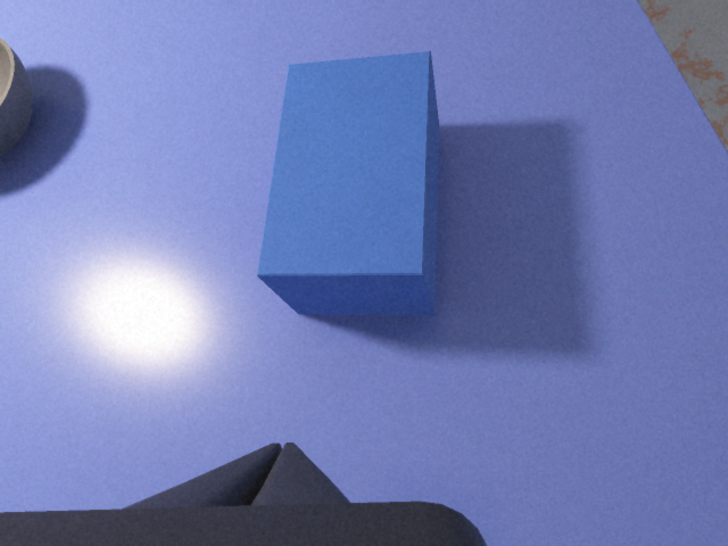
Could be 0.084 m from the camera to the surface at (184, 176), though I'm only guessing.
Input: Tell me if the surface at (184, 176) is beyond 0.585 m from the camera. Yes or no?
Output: No.
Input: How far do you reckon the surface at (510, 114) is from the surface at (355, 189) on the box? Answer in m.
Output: About 0.134 m.
